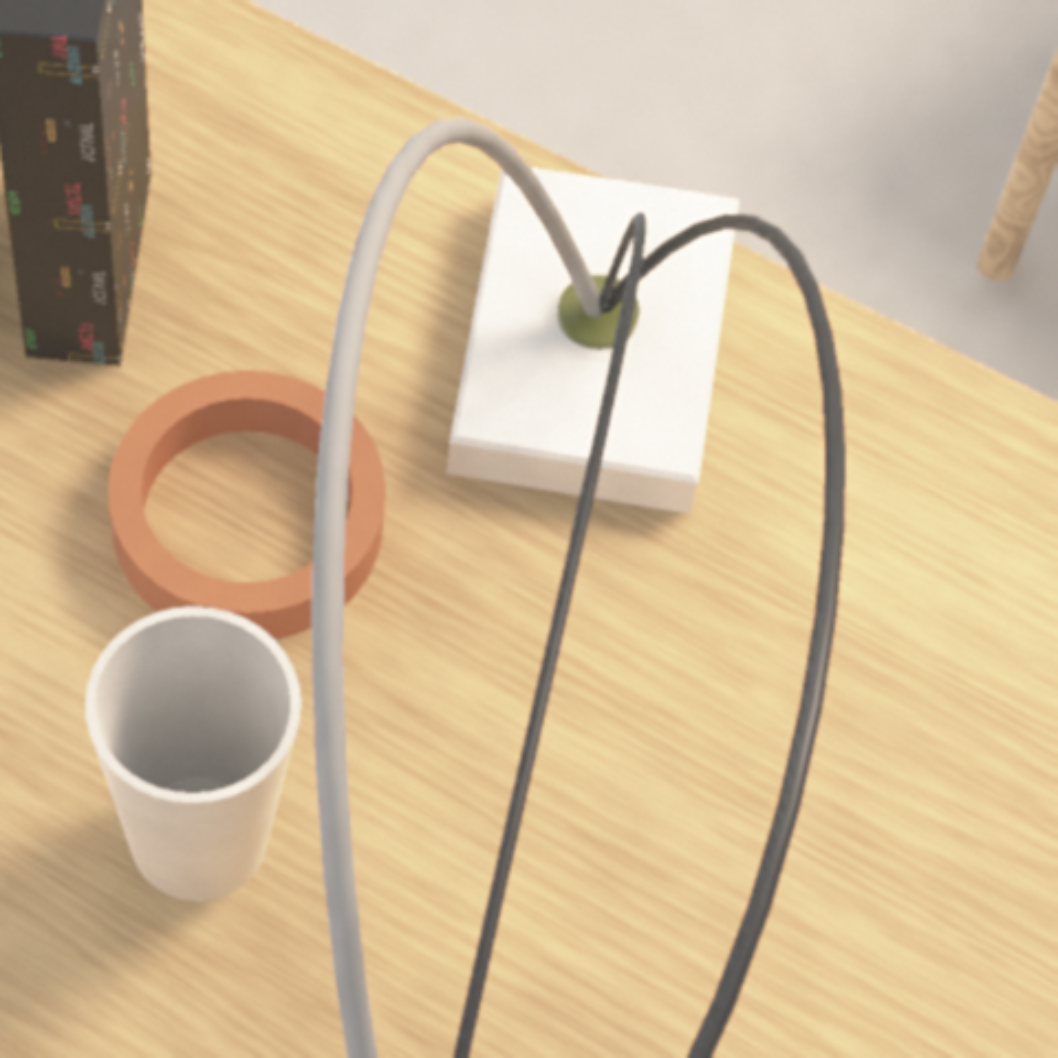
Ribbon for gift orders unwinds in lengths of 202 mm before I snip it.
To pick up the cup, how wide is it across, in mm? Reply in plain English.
It measures about 65 mm.
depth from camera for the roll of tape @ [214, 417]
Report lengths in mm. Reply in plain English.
1116 mm from the camera.
